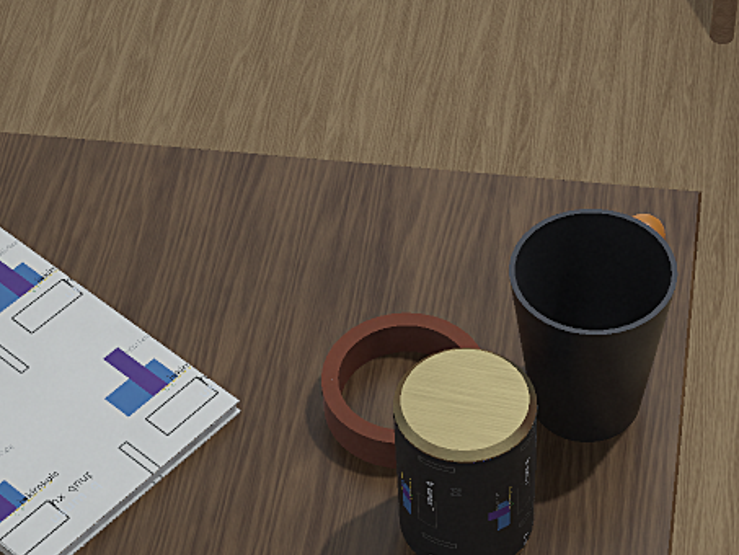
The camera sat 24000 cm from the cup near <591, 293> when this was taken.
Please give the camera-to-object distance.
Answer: About 119.1 cm, going by the photo. Is 24000 cm a typo?
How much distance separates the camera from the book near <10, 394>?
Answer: 121.6 cm
